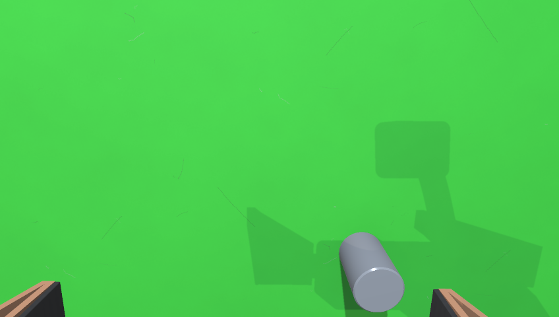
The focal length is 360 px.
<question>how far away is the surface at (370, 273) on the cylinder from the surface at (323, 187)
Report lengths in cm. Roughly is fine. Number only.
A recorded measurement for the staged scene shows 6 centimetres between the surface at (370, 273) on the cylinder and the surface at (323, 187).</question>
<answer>6</answer>
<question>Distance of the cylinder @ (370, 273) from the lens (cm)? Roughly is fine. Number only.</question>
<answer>20</answer>
